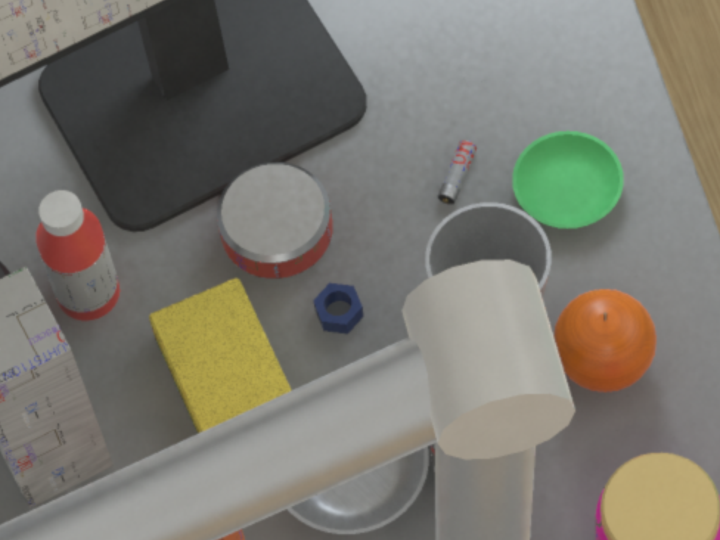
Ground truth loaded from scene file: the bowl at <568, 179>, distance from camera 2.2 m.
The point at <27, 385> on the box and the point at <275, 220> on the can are 0.28 m apart.
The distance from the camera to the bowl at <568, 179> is 2.2 m.
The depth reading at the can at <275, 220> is 2.17 m.
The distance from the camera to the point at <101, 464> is 2.11 m.
